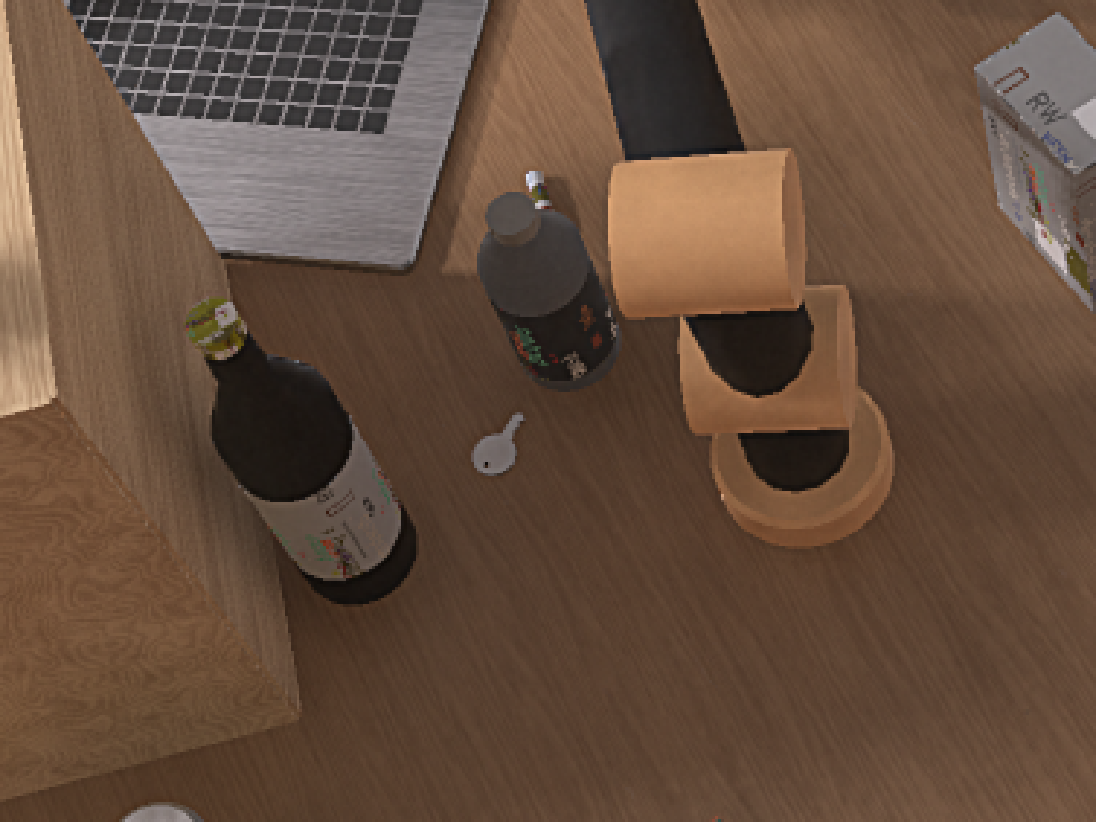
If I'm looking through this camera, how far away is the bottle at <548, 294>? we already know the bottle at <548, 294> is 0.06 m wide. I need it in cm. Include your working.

Real size: about 6.0 cm (your figure)
Edge pixels: (498, 311), (593, 267)
Size in the image = sqrt((593 - 498)^2 + (311 - 267)^2) = 105 px
Focal length: about 3050 px
Depth = focal length * real size / size in the image = 3050 * 6.0 / 105 = 174.3 cm
